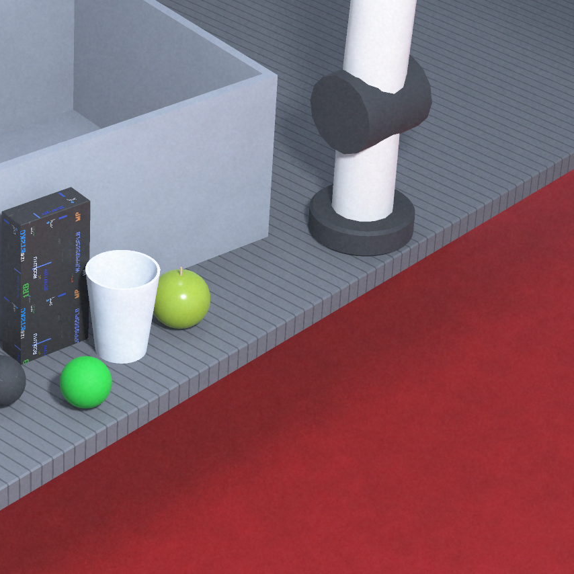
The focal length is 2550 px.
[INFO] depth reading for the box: 2.8 m
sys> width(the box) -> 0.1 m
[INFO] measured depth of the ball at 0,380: 2.8 m
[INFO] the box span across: 0.1 m
